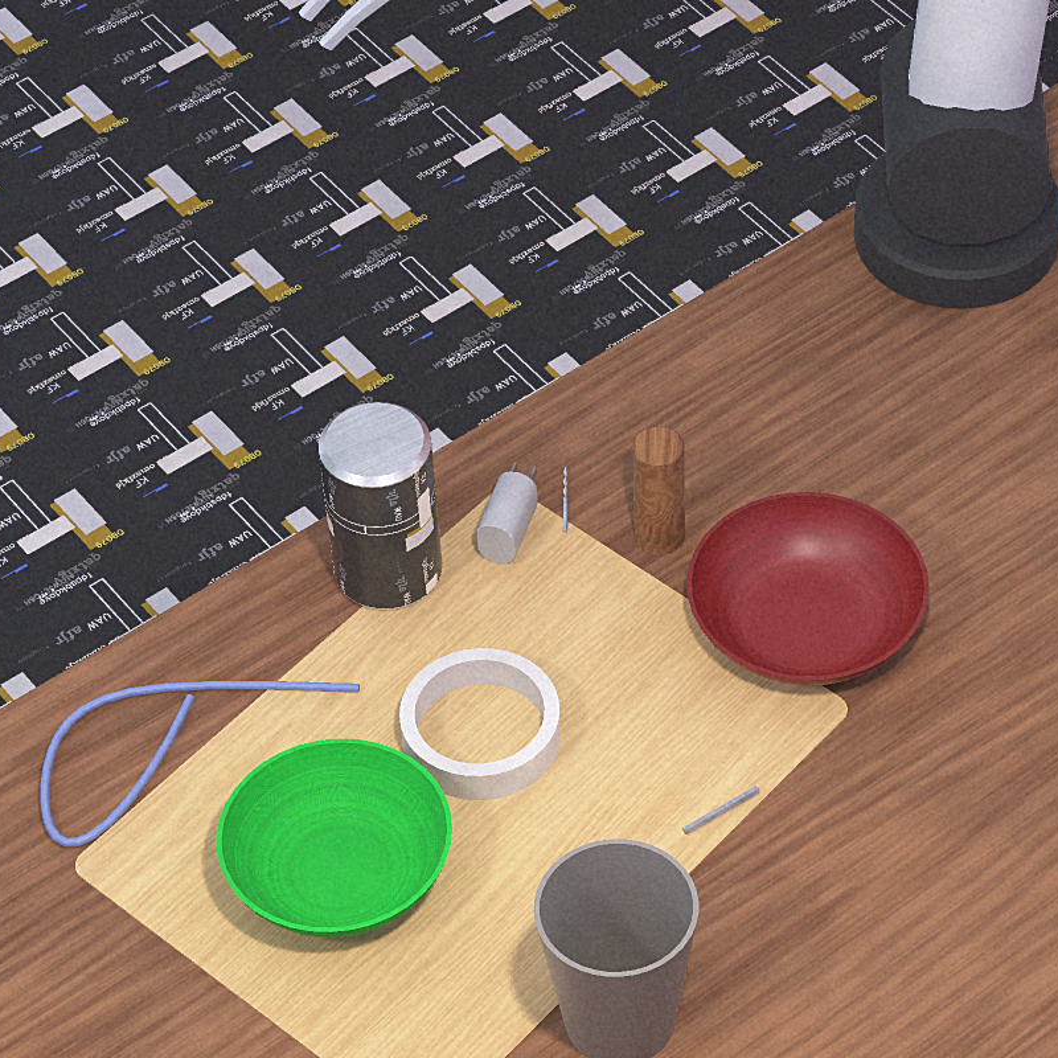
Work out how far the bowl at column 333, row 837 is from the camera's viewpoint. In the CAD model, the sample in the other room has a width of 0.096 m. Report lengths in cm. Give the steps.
Actual size ≈ 13.2 cm
Endpoints: (216, 837), (450, 837)
Apparent size = 450 - 216 = 234 px
Focal length ≈ 3500 px
Depth = focal length * actual size / apparent size = 3500 * 13.2 / 234 = 197.4 cm
